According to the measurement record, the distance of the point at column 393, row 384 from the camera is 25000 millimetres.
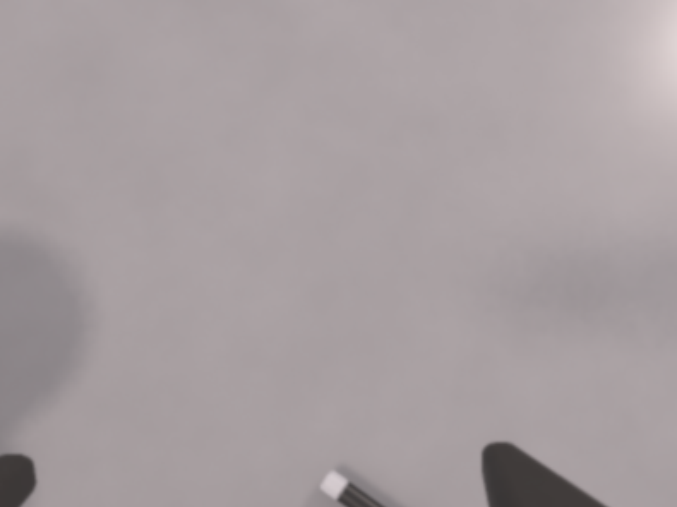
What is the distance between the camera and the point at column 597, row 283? about 366 millimetres
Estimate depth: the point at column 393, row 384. About 348 millimetres, going by the photo. Is 25000 millimetres a typo?
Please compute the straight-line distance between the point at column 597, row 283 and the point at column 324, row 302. about 133 millimetres
